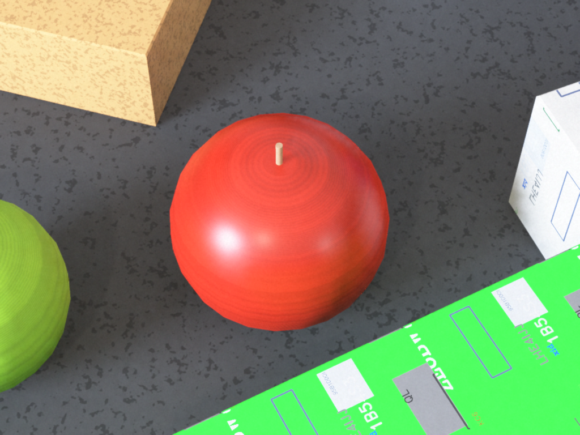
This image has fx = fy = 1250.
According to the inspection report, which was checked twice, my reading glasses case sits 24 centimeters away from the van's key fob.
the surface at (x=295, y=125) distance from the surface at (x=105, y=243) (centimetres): 11
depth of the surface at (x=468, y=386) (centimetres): 41
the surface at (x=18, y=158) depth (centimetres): 55
